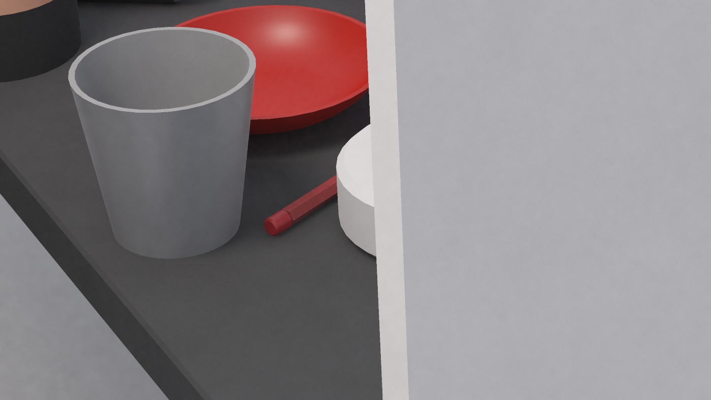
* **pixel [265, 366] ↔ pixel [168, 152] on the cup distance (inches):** 4.5
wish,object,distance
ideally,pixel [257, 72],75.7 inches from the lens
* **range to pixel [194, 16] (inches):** 55.9
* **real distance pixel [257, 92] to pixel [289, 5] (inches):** 4.5
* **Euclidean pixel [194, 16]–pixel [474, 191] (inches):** 24.3
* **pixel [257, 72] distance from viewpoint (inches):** 53
